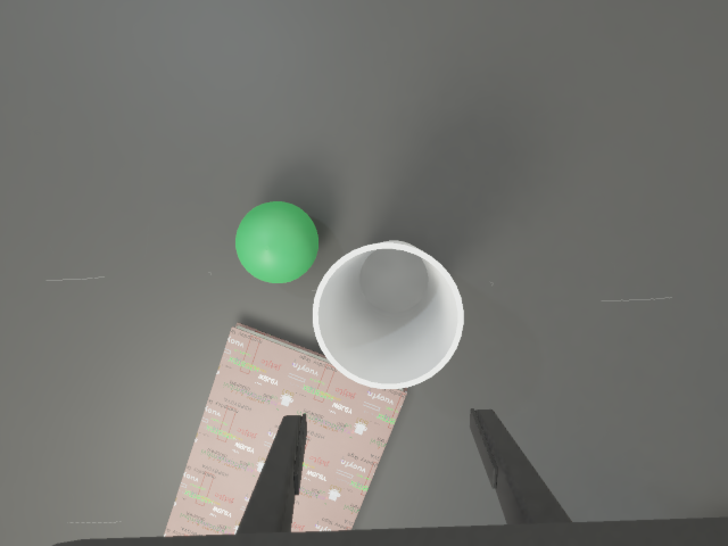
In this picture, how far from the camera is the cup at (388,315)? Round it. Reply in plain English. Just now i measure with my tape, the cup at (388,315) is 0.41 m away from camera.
That's 0.41 m.

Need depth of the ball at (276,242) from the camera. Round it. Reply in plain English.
The depth is 0.36 m.

